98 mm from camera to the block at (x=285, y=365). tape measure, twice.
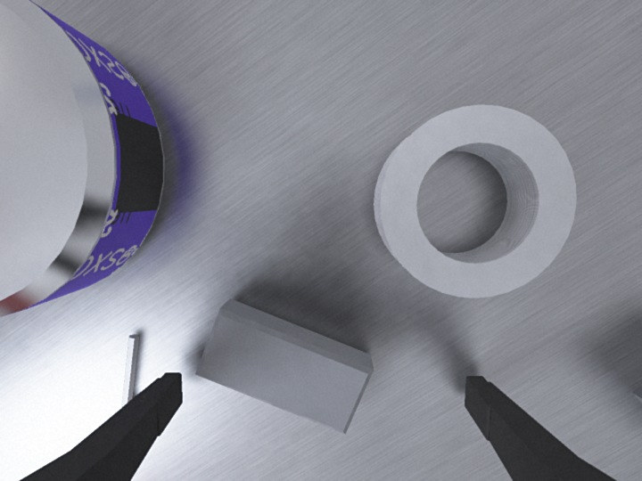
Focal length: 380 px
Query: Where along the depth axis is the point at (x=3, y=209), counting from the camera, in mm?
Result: 77 millimeters
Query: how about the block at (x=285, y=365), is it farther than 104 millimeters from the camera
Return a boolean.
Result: false
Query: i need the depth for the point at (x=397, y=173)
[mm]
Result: 87 millimeters
